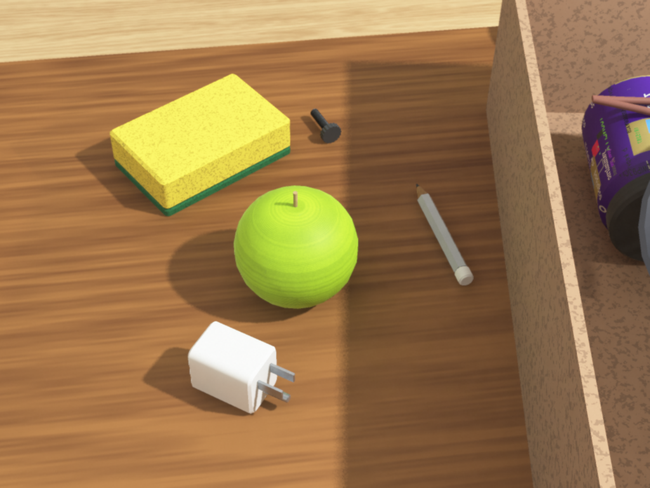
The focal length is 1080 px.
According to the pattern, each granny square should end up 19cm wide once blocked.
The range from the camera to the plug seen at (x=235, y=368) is 56cm.
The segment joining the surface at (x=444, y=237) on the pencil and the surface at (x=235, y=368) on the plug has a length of 17cm.
